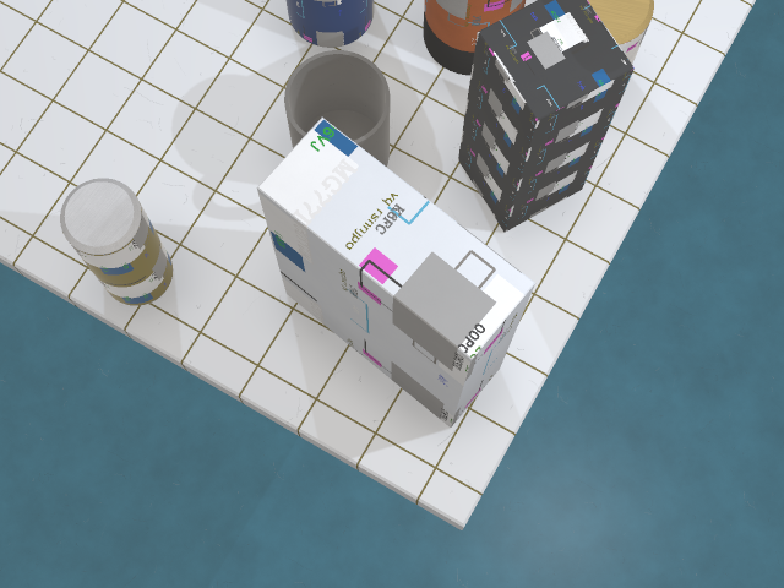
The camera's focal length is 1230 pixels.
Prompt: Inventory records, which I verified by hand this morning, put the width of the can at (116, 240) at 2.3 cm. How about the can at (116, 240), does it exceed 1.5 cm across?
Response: Yes.

